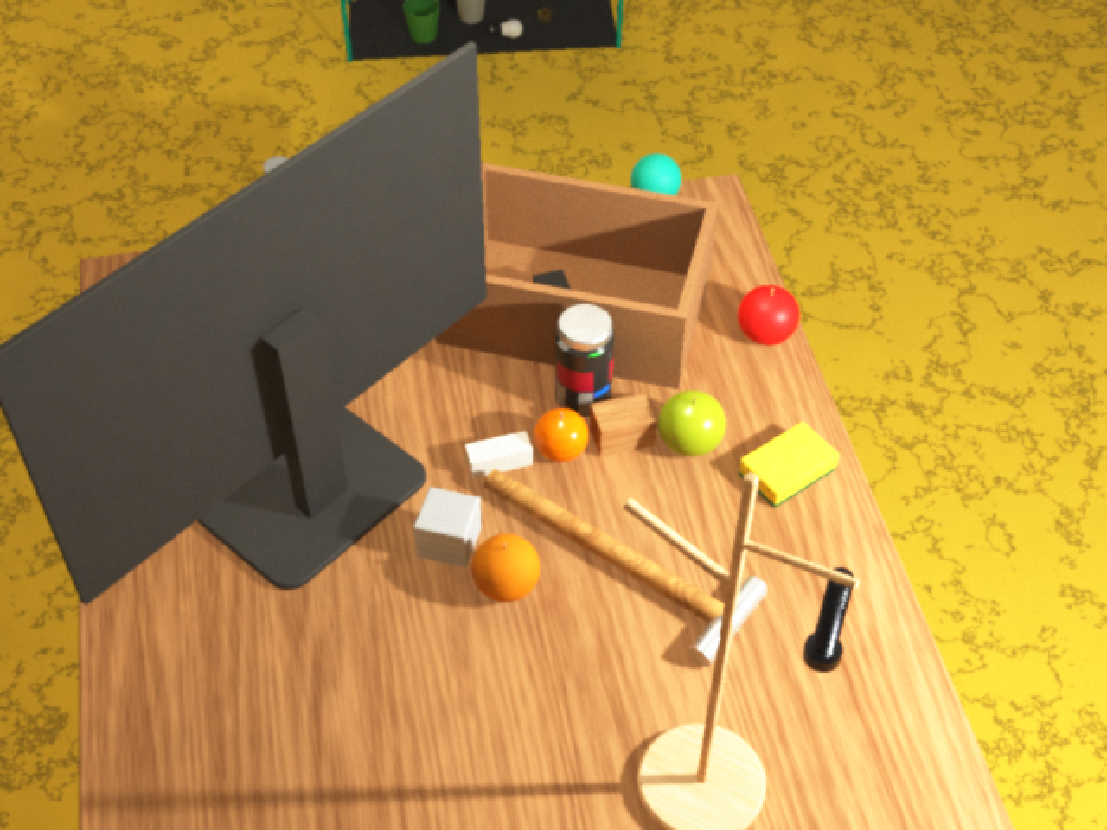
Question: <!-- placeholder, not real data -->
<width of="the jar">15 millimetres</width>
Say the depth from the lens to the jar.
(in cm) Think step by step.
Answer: Actual span ≈ 6.4 cm
Edge pixels: (556, 360), (613, 360)
Span in the image = 613 − 556 = 57 px
Focal length ≈ 1530 px
Distance from the camera = focal length × actual span / span in the image = 1530 × 6.4 / 57 = 171.8 cm
